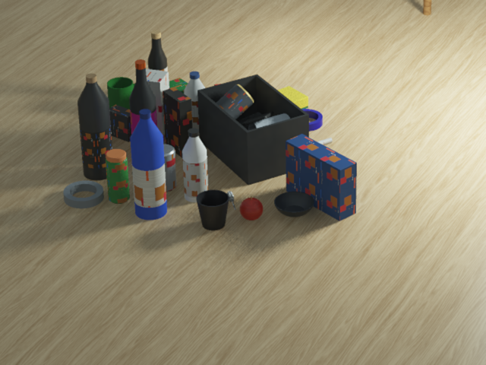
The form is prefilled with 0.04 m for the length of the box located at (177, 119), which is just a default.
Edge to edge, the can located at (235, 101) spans 0.08 m.
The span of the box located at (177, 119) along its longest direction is 0.2 m.
